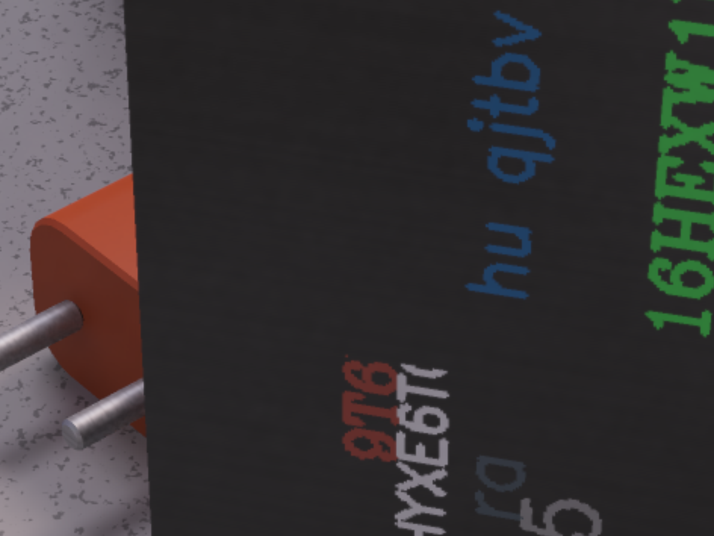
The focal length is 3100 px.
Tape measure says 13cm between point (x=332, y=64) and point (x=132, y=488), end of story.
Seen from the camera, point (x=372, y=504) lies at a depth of 31.6cm.
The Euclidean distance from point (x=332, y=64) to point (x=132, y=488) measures 13cm.
